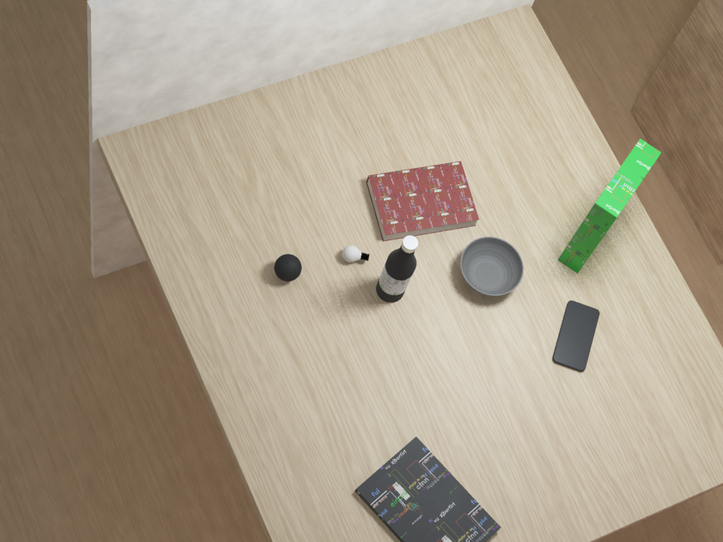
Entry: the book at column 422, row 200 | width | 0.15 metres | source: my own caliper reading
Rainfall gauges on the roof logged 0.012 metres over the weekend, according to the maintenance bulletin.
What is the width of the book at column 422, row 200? 0.15 metres.
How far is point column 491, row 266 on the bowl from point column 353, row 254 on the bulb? Roughly 0.31 metres.
